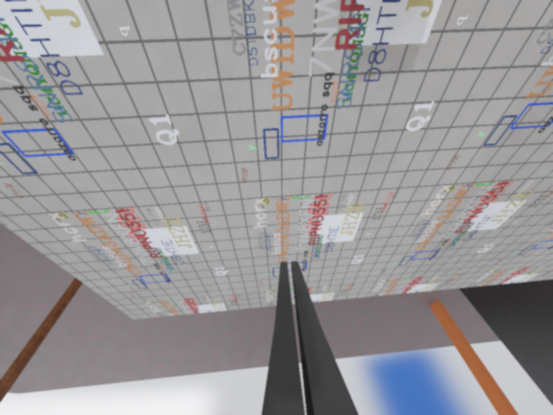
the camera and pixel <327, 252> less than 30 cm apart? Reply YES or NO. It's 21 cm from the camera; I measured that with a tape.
YES.
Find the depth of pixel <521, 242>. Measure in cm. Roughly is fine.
23
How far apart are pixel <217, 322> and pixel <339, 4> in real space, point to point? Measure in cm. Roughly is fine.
189
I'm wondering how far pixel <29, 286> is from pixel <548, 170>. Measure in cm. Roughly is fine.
184
